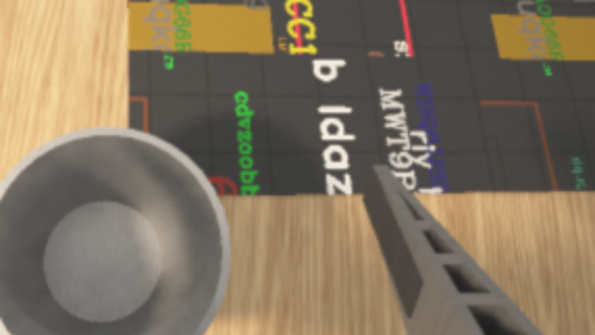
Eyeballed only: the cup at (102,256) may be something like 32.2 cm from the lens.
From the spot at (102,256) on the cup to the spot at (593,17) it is 32.7 cm.
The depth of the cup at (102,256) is 25.6 cm.
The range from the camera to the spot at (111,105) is 27.6 cm.
